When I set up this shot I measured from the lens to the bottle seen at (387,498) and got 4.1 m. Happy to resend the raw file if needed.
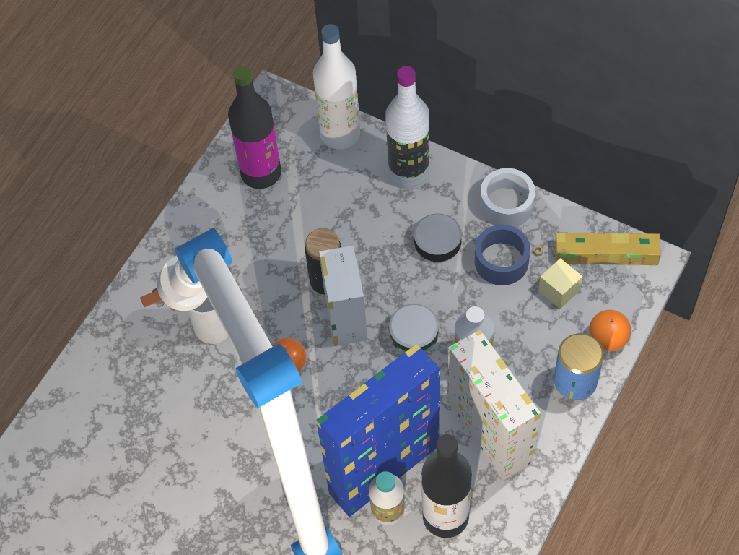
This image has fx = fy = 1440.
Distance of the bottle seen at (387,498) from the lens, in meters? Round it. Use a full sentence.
The bottle seen at (387,498) is at a depth of 4.1 m.
